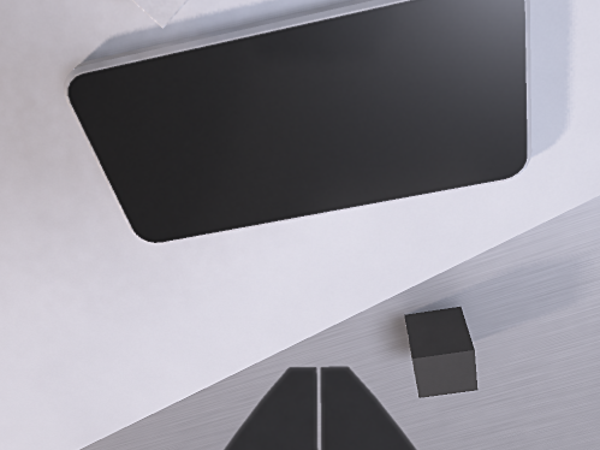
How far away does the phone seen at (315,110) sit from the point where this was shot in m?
0.183 m

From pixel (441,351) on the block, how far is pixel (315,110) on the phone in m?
0.114 m

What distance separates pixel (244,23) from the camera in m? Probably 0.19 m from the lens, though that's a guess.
0.176 m

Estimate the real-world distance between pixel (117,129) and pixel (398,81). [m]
0.096 m

